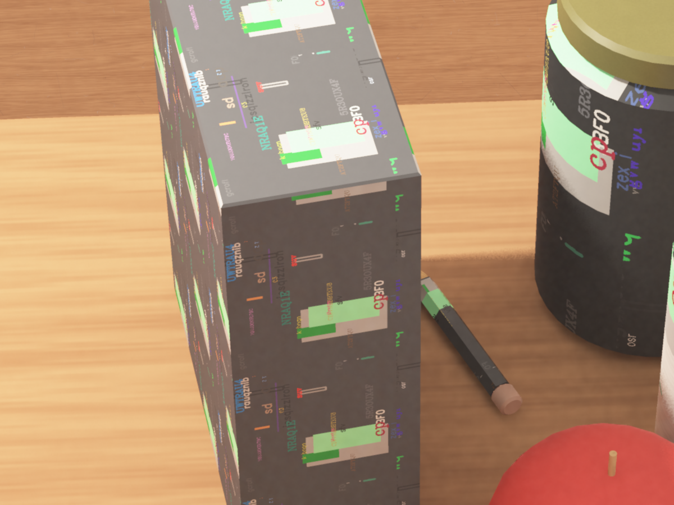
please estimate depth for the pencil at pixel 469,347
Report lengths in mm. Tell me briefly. It's about 1037 mm away.
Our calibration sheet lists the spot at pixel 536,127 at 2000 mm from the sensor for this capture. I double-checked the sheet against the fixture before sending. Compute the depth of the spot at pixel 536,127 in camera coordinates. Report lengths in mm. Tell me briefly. 2000 mm from the camera.
